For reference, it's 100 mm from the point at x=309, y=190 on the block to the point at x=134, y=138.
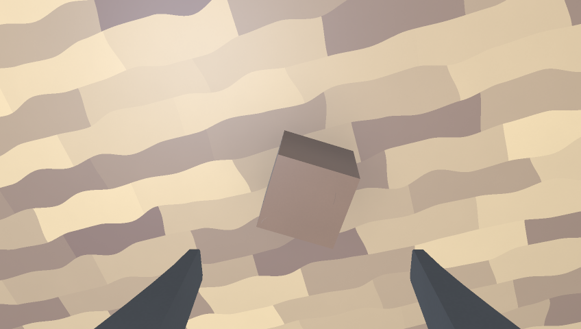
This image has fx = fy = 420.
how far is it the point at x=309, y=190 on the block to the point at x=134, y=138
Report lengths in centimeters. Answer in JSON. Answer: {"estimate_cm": 10}
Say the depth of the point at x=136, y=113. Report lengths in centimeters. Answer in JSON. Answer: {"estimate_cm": 21.4}
